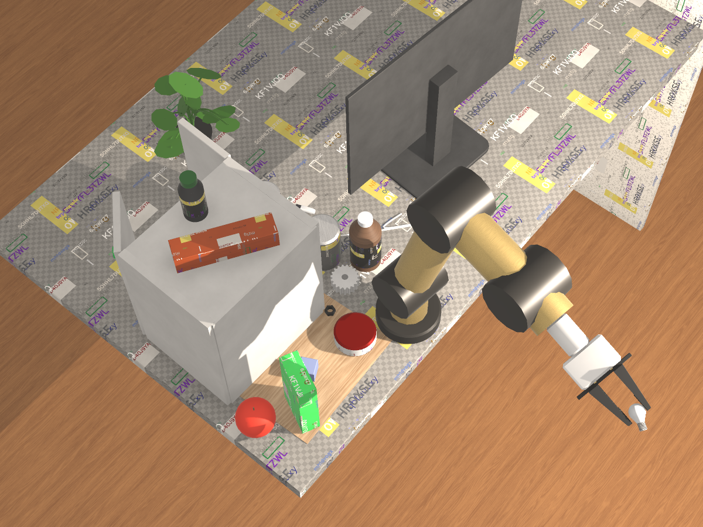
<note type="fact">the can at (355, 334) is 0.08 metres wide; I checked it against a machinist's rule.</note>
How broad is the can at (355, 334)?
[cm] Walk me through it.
Actual span = 8.0 cm, as given
There's nothing to calculate: the width is 8.0 cm.
